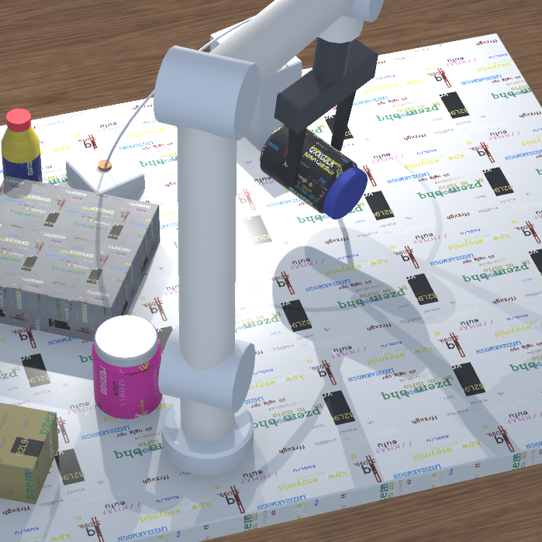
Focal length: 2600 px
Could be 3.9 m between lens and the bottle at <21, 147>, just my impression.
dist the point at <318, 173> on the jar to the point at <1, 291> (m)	0.4
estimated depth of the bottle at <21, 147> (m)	3.2
